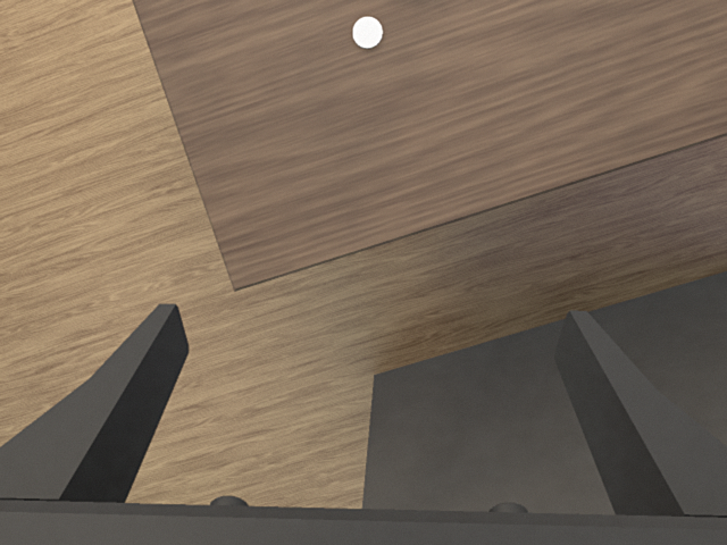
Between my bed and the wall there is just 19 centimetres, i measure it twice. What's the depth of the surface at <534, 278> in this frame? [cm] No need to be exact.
~106 centimetres
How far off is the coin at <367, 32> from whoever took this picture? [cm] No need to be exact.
~34 centimetres
